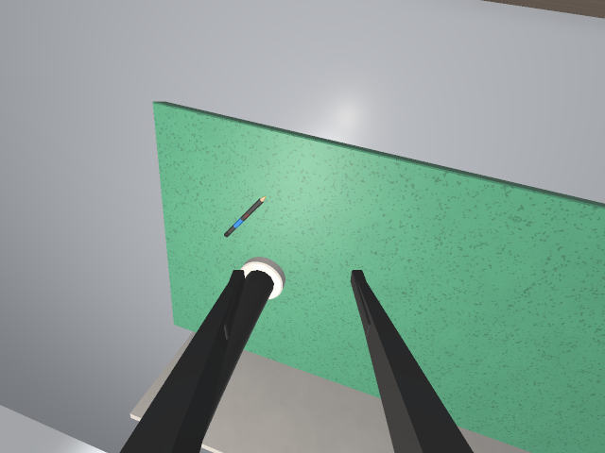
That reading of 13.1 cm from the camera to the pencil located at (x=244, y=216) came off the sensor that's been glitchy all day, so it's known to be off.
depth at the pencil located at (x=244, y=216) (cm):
45.1
